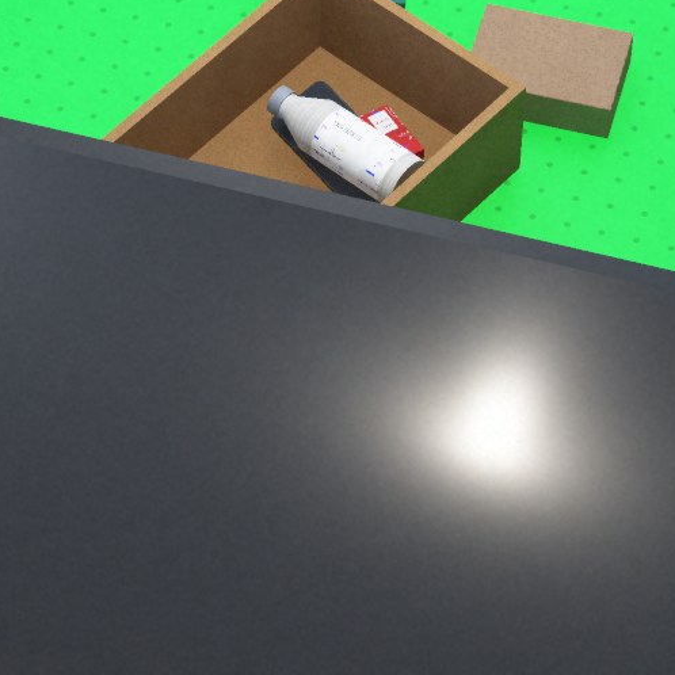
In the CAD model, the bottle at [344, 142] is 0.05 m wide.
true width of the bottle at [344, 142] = 0.05 m
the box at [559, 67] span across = 0.13 m
